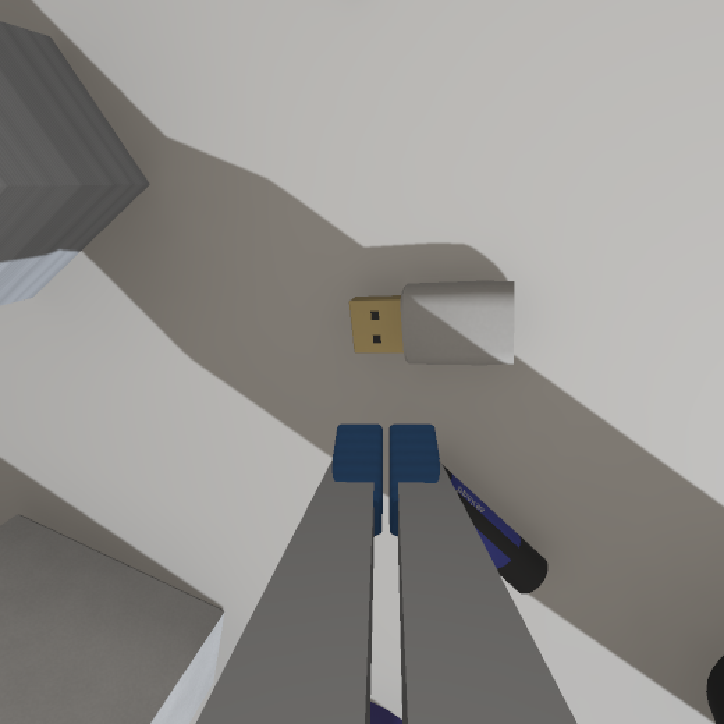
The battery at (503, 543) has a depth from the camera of 11 centimetres.
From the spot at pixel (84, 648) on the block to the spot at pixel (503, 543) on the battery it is 13 centimetres.
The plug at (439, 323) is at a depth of 9 centimetres.
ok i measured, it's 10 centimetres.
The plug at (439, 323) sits 10 centimetres from the camera.
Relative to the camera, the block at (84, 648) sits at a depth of 15 centimetres.
